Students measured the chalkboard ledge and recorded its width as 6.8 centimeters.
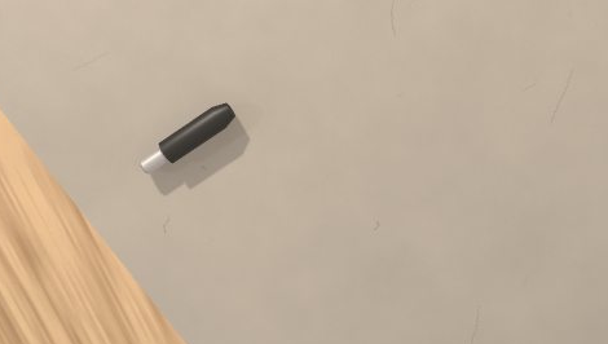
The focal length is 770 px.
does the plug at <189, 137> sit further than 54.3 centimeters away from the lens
no
